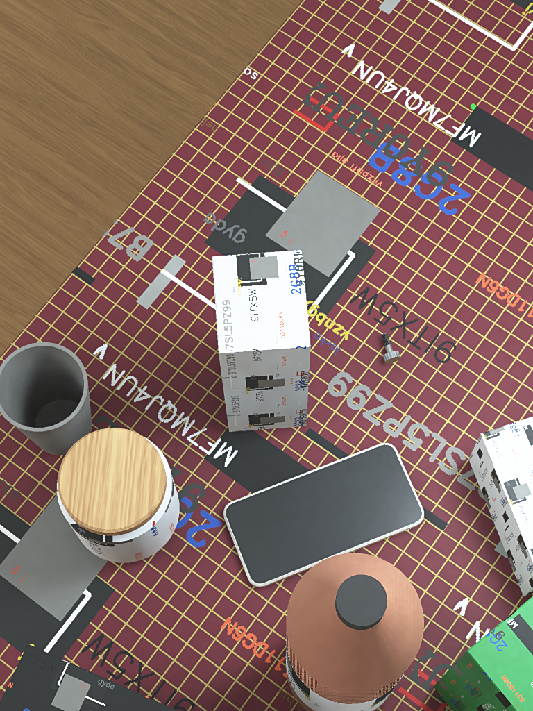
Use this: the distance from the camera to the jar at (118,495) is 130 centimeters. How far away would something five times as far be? 650 centimeters
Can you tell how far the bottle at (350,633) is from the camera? 102.5 centimeters
